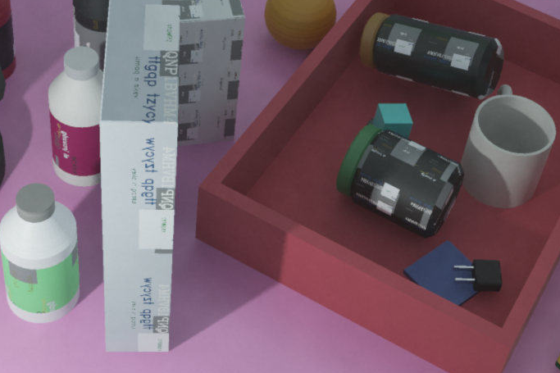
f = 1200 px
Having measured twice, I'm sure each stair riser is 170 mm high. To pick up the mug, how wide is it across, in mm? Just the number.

76

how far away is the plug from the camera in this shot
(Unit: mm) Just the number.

1080

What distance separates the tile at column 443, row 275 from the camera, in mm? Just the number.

1096

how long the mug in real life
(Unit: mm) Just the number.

109

